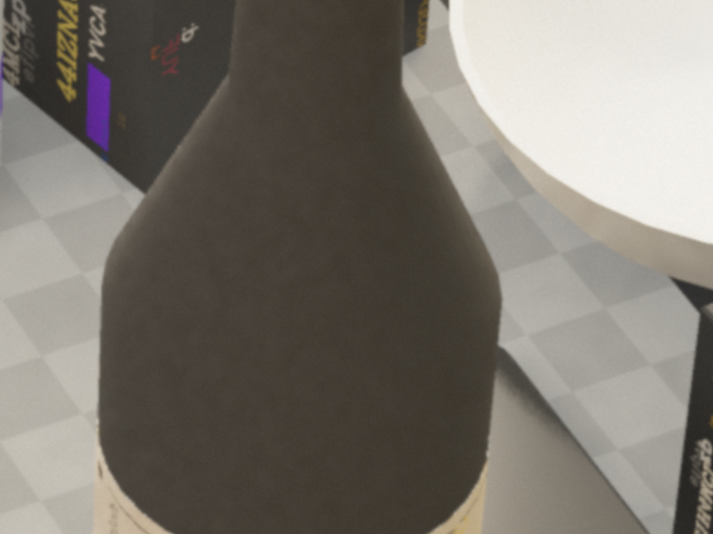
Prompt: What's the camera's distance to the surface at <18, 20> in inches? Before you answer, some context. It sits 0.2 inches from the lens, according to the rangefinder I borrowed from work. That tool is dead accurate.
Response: That 0.2 inches doesn't fit this picture. I'd estimate 56 inches.

